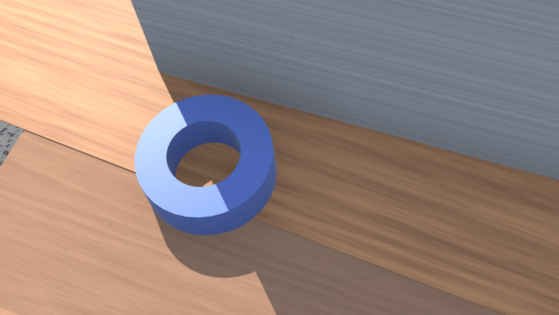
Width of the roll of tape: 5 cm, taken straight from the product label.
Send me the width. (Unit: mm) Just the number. 50
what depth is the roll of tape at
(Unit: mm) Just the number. 275
